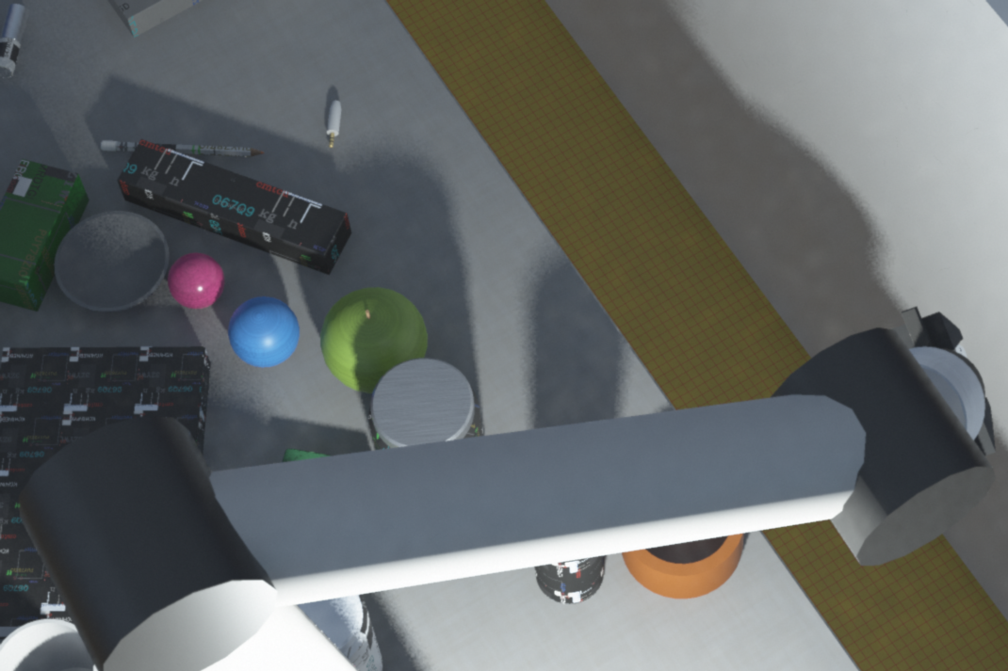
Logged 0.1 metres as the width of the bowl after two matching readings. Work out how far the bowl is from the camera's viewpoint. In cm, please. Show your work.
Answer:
Real span ≈ 10.0 cm, as given
Endpoints: (55, 261), (168, 261)
Span in the image = 168 - 55 = 113 px
Focal length ≈ 2480 px
Distance = focal length * real span / span in the image = 2480 * 10.0 / 113 = 219.5 cm
